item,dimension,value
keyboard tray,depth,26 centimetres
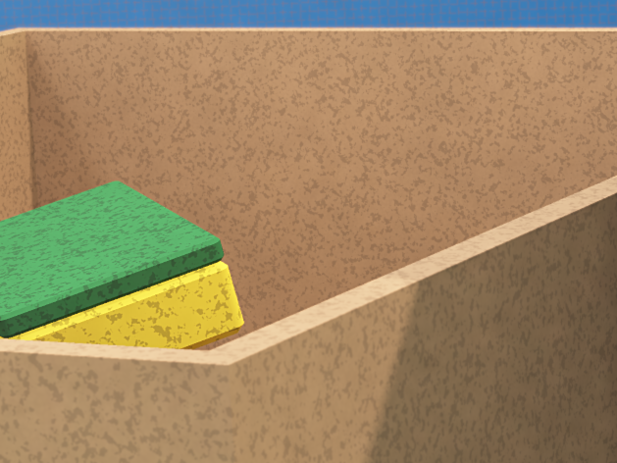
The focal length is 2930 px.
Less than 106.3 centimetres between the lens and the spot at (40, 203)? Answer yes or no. yes
